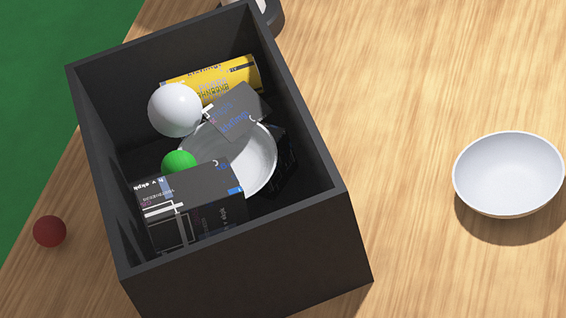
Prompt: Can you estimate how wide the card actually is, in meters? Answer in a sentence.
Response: Edge to edge, the card spans 0.05 m.

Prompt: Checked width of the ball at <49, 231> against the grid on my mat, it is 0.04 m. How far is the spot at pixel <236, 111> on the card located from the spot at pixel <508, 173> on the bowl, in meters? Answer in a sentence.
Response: The 3D distance between the spot at pixel <236, 111> on the card and the spot at pixel <508, 173> on the bowl comes to 0.33 m.

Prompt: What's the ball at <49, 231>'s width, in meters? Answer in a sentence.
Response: Edge to edge, the ball at <49, 231> spans 0.04 m.

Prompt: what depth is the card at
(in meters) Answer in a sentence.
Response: The card has a depth from the camera of 1.21 m.

